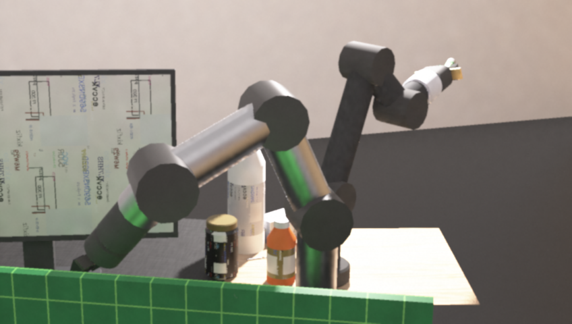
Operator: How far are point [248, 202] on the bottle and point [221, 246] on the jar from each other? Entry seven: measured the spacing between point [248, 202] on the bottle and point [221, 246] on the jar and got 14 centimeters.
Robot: 14 centimeters.
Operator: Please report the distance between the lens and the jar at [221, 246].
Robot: 182 centimeters.
